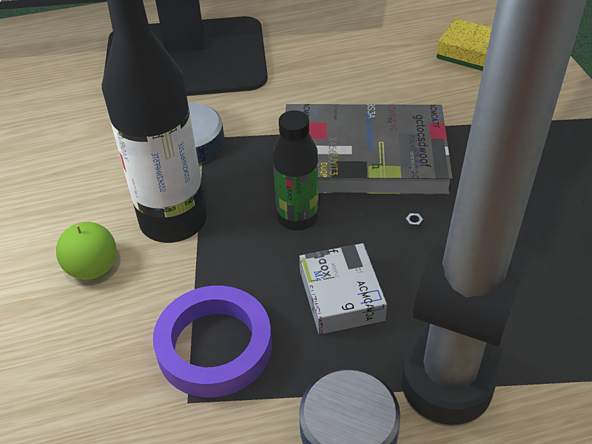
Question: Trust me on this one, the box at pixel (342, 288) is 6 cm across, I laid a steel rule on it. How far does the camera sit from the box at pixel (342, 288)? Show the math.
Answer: Physical size ≈ 6.0 cm, as given
Opposite edges: (307, 295), (377, 280)
Size in pixels = √((377 − 307)² + (295 − 280)²) = 72 px
Focal length ≈ 740 px
Depth = focal length × physical size / size in pixels = 740 × 6.0 / 72 = 61.7 cm
